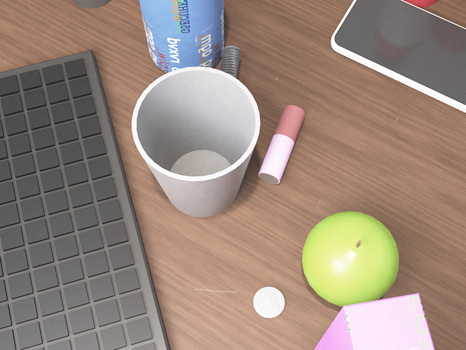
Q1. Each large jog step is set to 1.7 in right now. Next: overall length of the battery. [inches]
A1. 2.6

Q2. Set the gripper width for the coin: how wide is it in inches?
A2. 0.9

